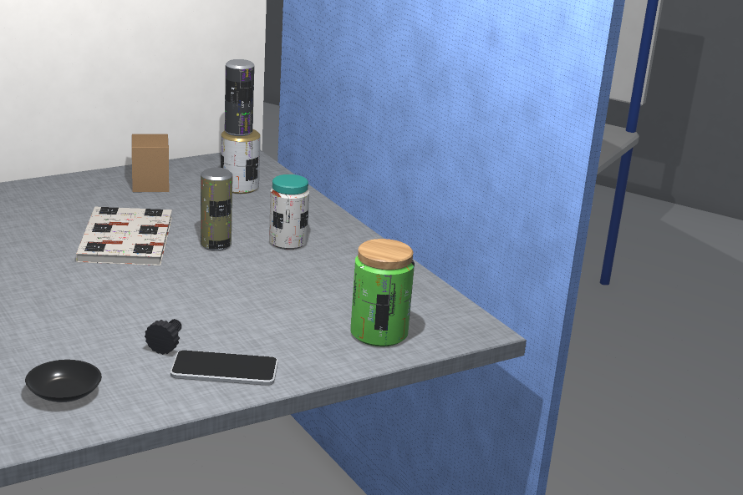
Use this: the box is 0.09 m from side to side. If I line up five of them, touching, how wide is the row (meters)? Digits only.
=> 0.45
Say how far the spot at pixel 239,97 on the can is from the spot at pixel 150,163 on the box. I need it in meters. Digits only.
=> 0.28
